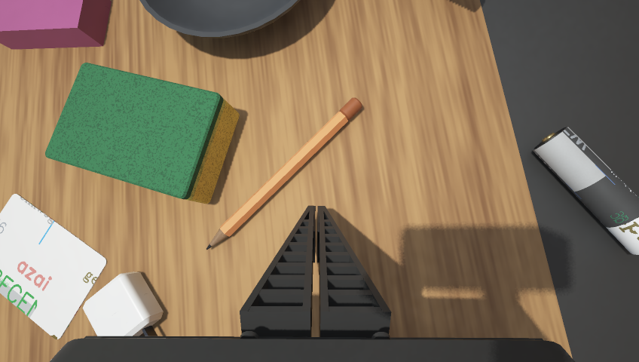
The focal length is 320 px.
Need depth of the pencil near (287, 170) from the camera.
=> About 17.8cm from the camera.
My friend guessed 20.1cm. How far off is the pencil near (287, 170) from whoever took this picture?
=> The depth is 17.8cm.
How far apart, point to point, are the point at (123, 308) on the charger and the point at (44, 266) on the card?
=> roughly 7.3cm
